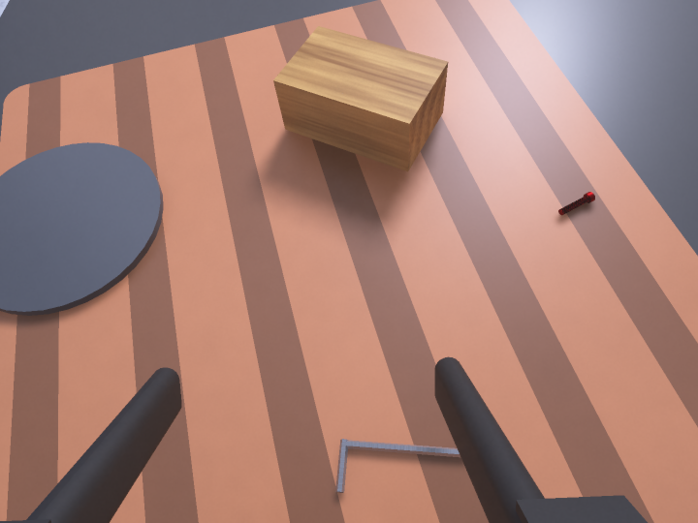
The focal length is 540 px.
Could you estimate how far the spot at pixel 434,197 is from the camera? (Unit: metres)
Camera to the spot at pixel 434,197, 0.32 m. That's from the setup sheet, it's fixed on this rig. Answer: 0.32 m.
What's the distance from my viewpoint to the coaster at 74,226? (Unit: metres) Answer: 0.32 m.
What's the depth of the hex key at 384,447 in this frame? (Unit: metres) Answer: 0.25 m.
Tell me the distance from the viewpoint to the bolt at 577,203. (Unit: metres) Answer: 0.3 m.
